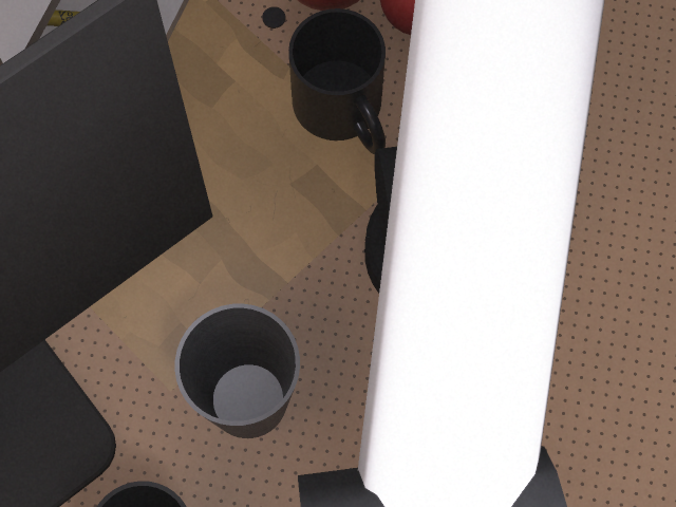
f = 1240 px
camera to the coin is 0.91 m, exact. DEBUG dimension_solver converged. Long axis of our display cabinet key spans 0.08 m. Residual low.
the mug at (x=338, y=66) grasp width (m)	0.06
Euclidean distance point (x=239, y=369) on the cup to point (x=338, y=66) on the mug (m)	0.23
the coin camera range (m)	0.91
